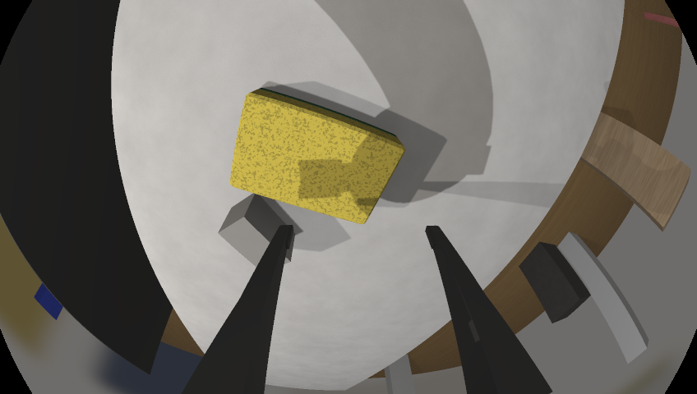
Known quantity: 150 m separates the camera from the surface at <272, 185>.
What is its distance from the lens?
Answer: Roughly 152 mm. The 150 m figure must have the wrong number or unit.
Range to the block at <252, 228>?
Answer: 161 mm.
